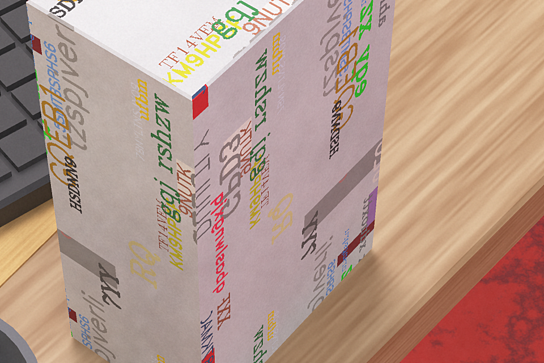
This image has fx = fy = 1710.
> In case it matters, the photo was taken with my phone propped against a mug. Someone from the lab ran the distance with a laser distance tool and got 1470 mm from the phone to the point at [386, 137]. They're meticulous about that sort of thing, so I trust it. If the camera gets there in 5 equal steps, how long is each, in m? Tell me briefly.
That comes to 0.294 metres.
